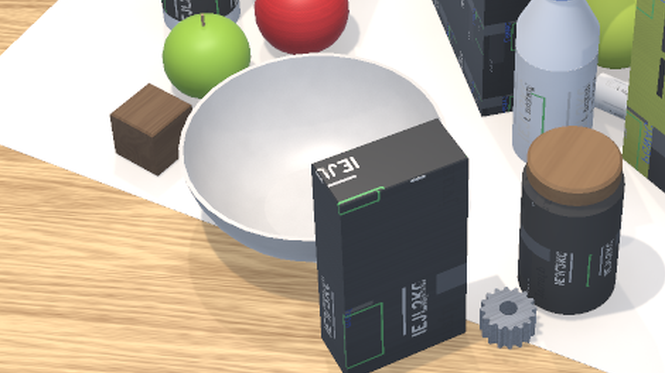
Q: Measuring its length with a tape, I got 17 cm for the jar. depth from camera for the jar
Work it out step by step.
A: Actual span = 17.0 cm (your figure)
Edge pixels: (563, 314), (577, 125)
Apparent span = sqrt((577 - 563)^2 + (314 - 125)^2) = 190 px
Focal length ≈ 1740 px
Distance from the camera = focal length * actual span / apparent span = 1740 * 17.0 / 190 = 155.7 cm
